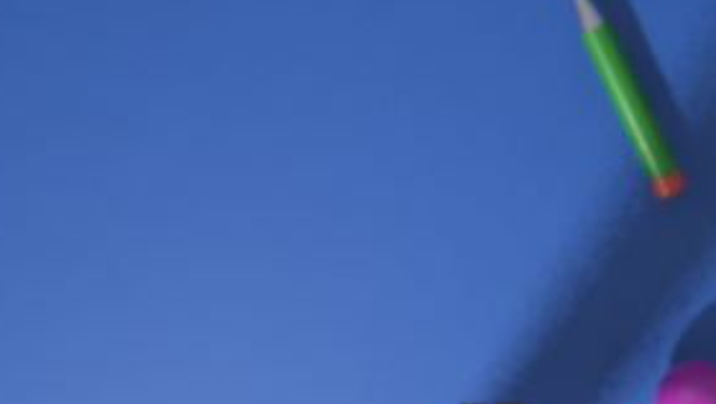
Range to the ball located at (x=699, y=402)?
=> About 35.5 cm
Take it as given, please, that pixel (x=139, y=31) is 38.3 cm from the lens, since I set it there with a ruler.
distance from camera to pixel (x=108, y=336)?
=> About 42.4 cm
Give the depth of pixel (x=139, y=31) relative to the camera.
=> 38.3 cm
